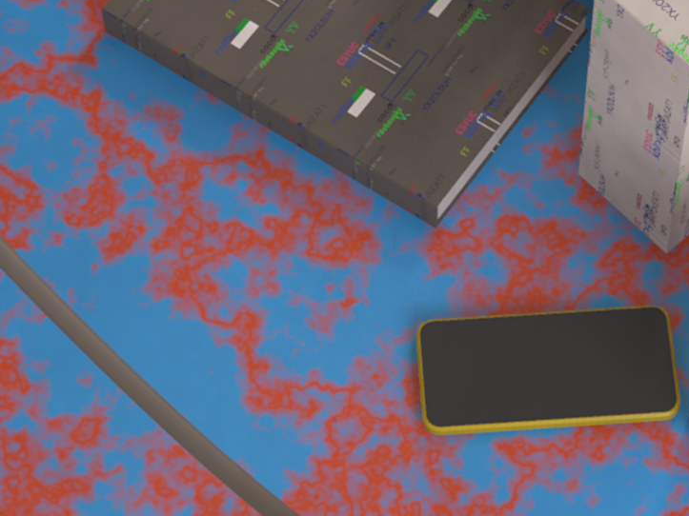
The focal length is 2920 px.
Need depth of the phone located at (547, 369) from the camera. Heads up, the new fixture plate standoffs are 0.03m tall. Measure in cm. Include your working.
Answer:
Physical size ≈ 14.1 cm
Edges: (419, 378), (675, 361)
Apparent size = √((675 − 419)² + (378 − 361)²) = 257 px
Depth = focal length × physical size ÷ apparent size = 2920 × 14.1 ÷ 257 = 160.2 cm
